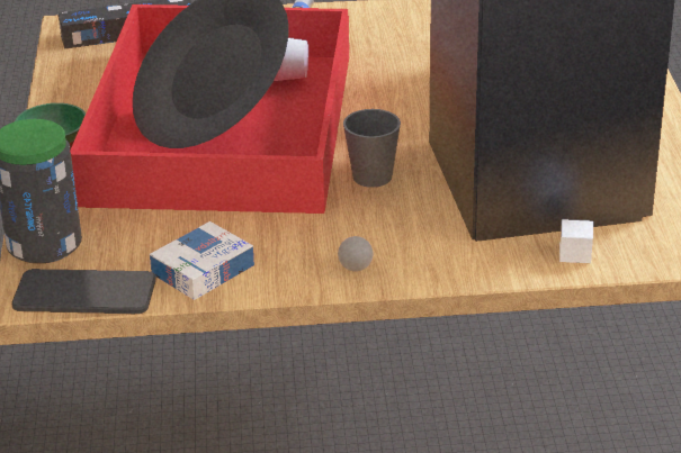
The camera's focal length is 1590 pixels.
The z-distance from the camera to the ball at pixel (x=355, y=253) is 1.78 metres.
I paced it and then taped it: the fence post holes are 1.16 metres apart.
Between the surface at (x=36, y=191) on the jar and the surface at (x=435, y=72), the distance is 0.51 metres.
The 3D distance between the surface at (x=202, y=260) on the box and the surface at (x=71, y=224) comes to 0.16 metres.
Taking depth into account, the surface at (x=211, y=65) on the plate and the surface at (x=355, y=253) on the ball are 0.38 metres apart.
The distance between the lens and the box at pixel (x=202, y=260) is 1.78 metres.
